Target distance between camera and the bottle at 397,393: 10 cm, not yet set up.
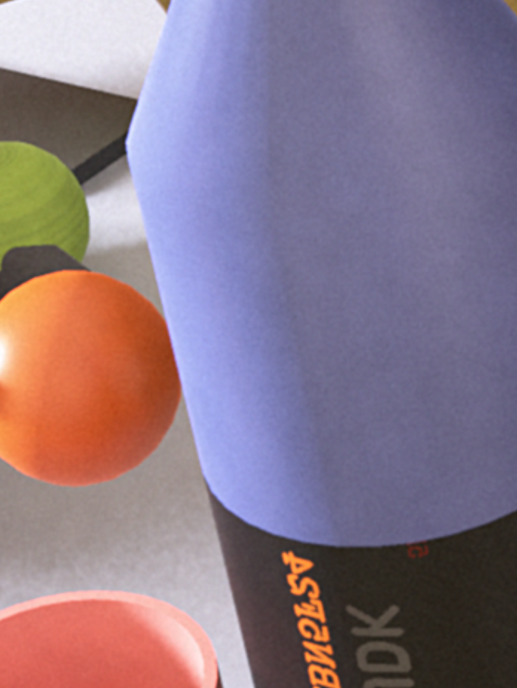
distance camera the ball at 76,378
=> 69.4 cm
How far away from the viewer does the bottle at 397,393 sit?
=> 53.4 cm
